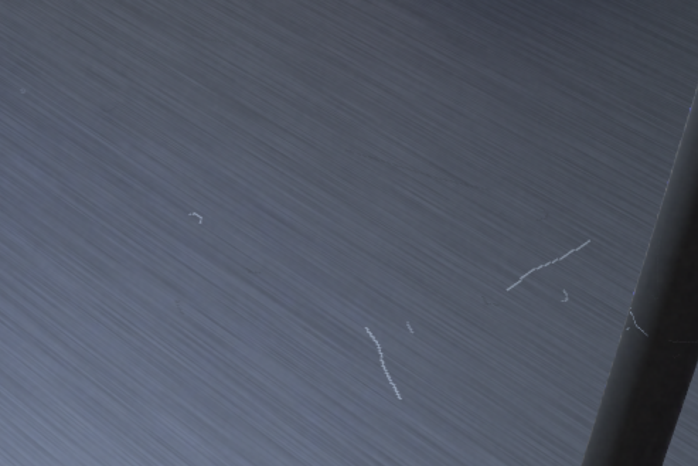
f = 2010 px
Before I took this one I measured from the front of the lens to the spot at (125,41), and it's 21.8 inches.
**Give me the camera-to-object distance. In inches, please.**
21.8 inches.

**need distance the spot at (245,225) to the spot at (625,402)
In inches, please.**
Roughly 9.4 inches.

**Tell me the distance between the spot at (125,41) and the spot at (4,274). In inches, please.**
Roughly 3.9 inches.

